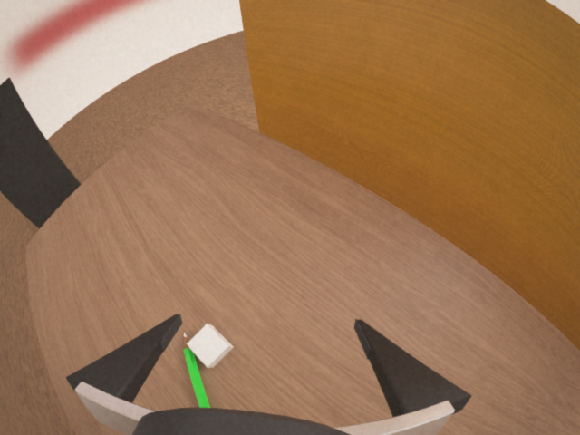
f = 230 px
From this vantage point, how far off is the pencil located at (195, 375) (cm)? 17.4 centimeters
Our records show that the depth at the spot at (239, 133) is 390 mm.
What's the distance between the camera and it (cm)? 39 centimeters
